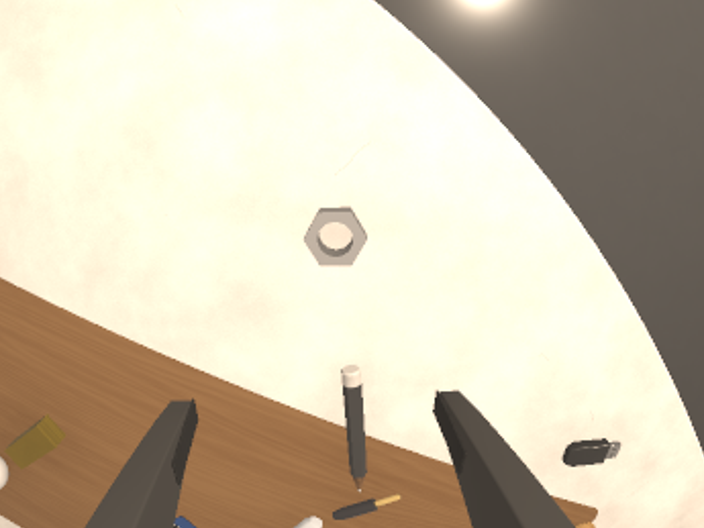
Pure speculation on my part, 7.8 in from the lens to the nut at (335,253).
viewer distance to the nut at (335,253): 8.3 in.
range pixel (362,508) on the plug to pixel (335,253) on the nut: 6.9 in.
